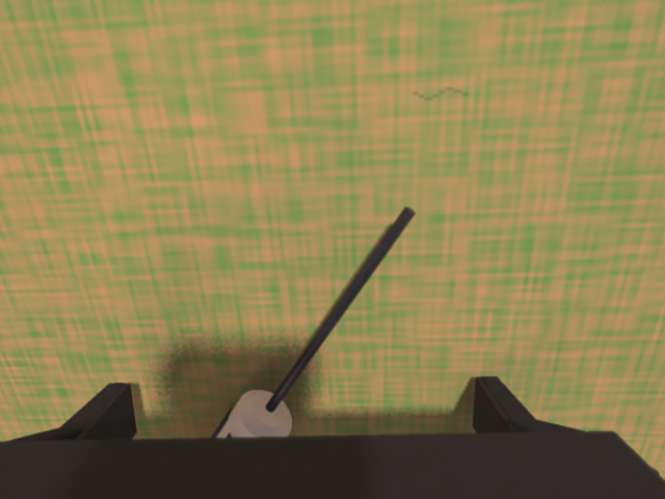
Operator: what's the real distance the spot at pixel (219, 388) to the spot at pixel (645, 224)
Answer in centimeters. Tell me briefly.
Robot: I'd say 14 cm.
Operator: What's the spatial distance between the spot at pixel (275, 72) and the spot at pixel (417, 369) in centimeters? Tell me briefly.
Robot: Roughly 10 cm in a straight line.
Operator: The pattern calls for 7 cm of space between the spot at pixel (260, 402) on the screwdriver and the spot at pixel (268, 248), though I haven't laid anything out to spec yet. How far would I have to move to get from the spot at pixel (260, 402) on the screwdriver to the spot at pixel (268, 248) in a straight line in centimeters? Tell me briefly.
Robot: About 5 cm.
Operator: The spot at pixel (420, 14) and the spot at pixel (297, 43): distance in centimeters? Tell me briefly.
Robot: About 3 cm apart.
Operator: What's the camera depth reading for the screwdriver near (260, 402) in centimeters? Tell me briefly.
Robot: Maybe 13 cm.
